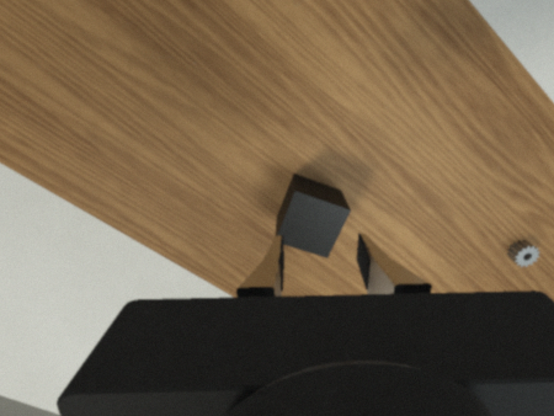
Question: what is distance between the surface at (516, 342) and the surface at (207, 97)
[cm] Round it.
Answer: About 24 cm.

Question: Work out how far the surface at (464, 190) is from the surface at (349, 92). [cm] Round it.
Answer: About 14 cm.

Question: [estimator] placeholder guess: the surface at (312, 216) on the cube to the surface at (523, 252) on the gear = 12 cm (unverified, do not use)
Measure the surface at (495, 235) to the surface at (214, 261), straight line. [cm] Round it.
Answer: About 28 cm.

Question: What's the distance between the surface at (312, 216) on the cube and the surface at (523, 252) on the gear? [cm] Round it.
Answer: About 22 cm.

